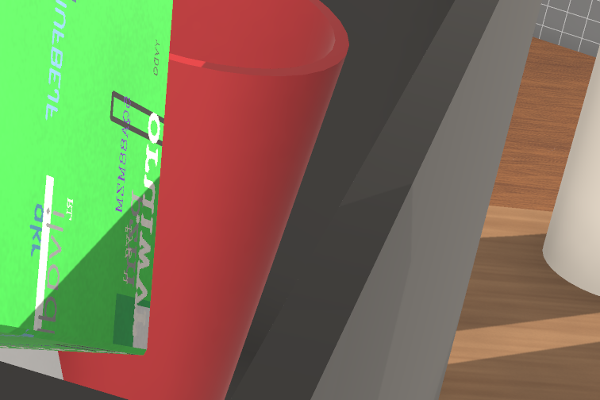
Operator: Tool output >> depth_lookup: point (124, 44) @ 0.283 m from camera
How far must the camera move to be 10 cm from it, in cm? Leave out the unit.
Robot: 18.3
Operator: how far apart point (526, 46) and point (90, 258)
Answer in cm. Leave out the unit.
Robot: 38.5
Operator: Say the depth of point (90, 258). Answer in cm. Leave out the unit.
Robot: 27.1
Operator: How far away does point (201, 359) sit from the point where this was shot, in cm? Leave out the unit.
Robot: 42.7
